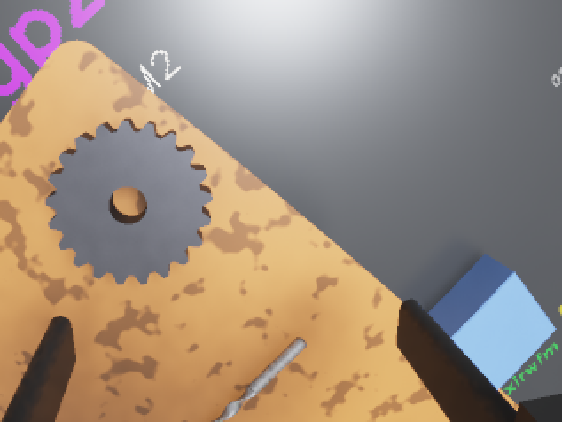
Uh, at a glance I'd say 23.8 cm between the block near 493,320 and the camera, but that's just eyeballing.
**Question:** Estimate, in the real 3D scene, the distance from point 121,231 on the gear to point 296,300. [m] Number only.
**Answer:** 0.071

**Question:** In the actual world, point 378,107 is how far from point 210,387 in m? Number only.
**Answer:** 0.125

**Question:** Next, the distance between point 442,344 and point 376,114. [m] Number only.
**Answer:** 0.097

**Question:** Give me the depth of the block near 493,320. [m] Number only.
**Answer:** 0.2

